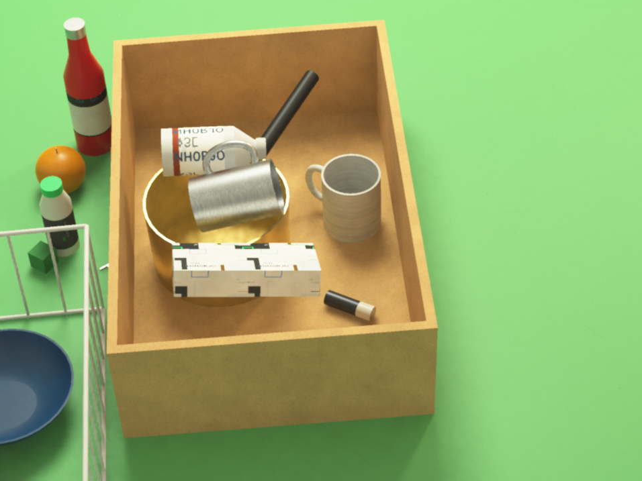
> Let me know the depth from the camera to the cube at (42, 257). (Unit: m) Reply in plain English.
Close to 2.16 metres.
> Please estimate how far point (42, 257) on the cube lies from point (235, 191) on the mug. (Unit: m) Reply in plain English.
Around 0.32 metres.
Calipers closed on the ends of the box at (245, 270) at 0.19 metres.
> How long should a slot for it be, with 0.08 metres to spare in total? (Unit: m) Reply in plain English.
That would be 0.27 metres.
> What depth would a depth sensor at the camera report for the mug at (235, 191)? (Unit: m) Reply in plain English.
2.05 metres from the camera.
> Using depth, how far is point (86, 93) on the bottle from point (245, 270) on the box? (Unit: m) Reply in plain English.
Straight line: 0.47 metres.
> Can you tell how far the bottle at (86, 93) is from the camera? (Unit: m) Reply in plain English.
It's 2.27 metres away.
